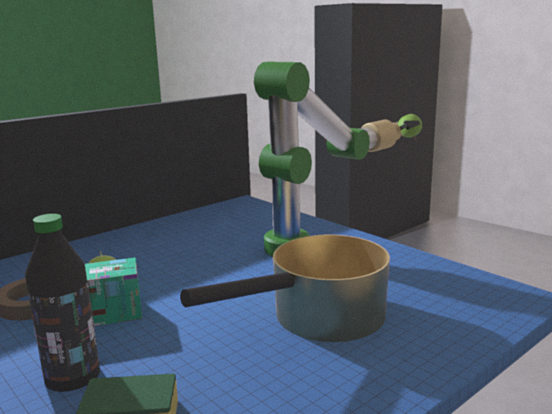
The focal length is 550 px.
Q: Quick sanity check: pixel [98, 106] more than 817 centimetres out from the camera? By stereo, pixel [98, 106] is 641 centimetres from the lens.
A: No.
